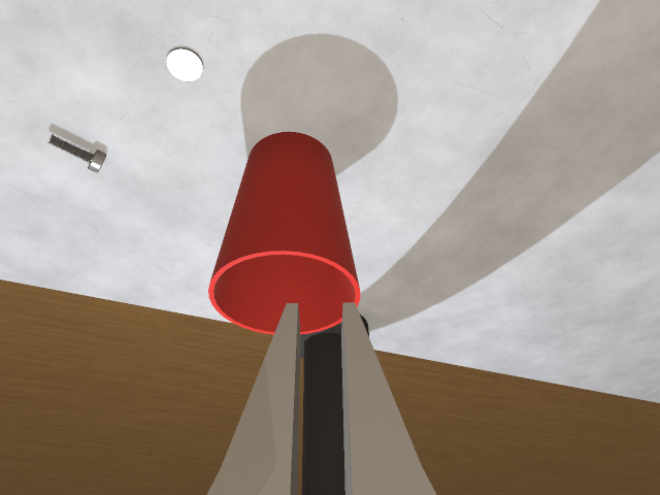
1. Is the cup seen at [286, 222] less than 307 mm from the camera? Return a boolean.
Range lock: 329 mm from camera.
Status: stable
False
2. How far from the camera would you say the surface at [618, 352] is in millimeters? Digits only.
732
